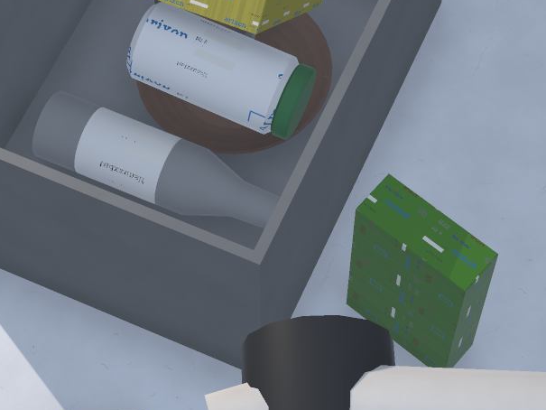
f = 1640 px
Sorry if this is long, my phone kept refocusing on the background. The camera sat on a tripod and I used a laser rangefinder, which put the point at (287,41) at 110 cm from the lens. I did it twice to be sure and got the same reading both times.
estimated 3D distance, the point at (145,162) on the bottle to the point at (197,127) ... 6 cm
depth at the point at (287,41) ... 110 cm
